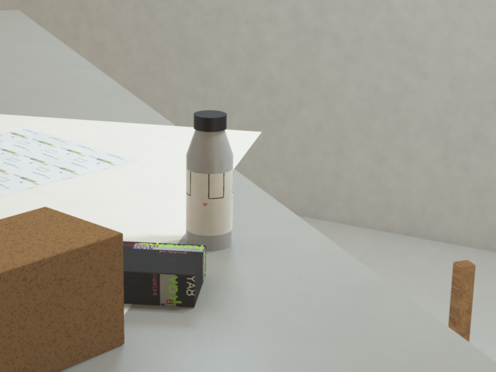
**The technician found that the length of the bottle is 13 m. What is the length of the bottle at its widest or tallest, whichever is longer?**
13 m can't be right. It looks like about 12.9 centimetres.

